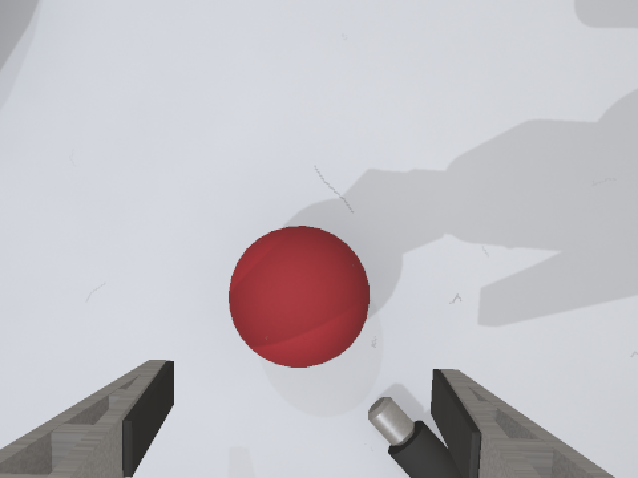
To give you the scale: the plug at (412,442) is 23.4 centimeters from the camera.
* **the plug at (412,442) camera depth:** 23.4 centimeters.
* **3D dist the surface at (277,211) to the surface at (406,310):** 7.3 centimeters.
